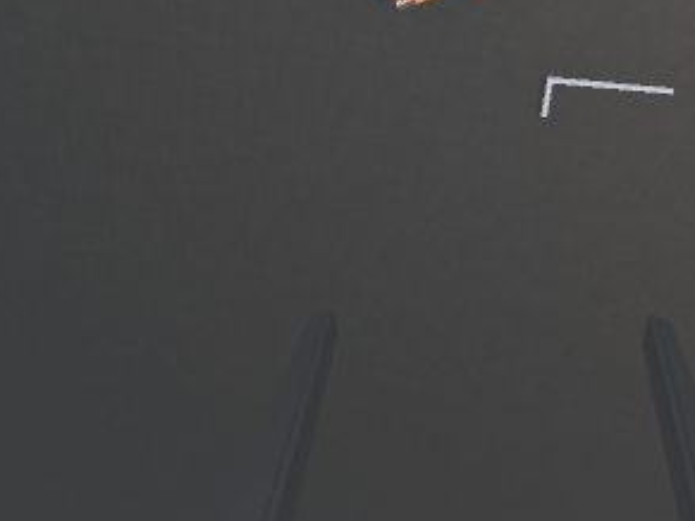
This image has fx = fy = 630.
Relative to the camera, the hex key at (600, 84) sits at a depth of 32 cm.
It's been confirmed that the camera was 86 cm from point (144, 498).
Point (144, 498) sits 86 cm from the camera.
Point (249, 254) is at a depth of 49 cm.
